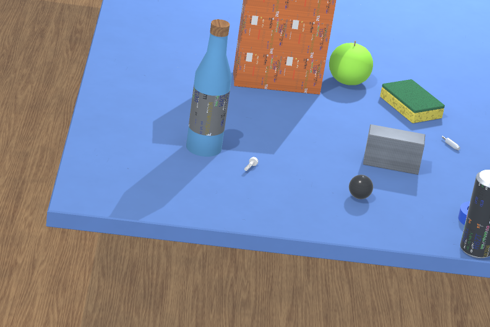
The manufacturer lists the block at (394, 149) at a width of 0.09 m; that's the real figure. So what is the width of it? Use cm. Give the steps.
Physical span = 9.0 cm (from the question)
No estimate is needed, so the answer is 9.0 cm.
